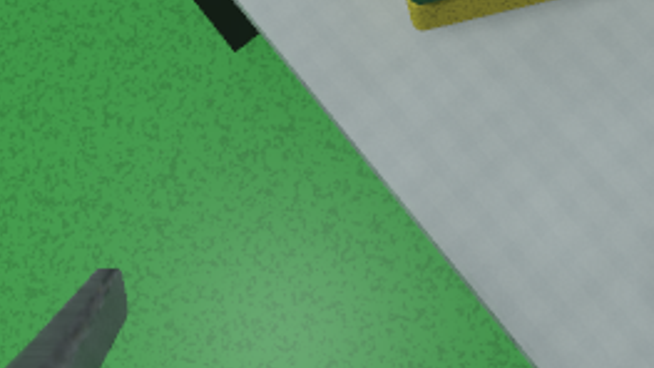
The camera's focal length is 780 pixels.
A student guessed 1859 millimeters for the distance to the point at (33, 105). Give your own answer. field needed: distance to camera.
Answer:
1234 millimeters.
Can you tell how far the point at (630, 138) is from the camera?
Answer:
227 millimeters.
